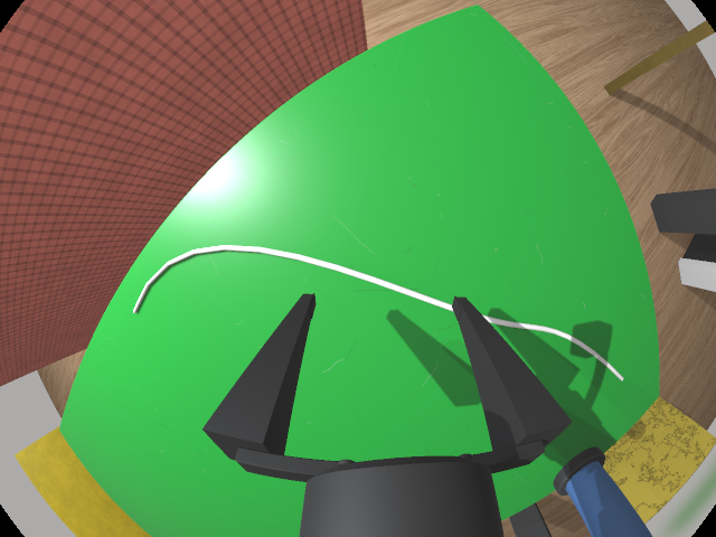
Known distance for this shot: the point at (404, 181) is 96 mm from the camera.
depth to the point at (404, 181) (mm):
96
